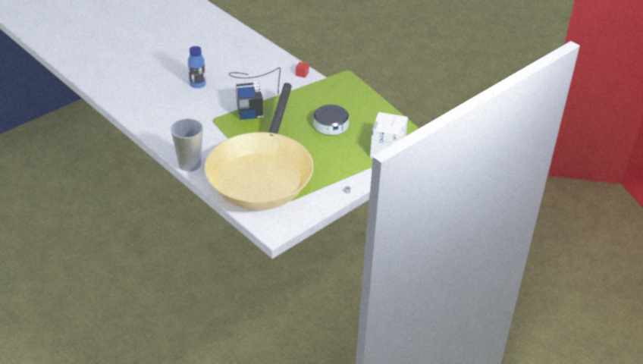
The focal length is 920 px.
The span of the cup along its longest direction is 0.12 m.
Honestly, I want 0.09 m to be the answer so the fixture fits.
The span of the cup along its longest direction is 0.12 m.
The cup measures 0.06 m across.
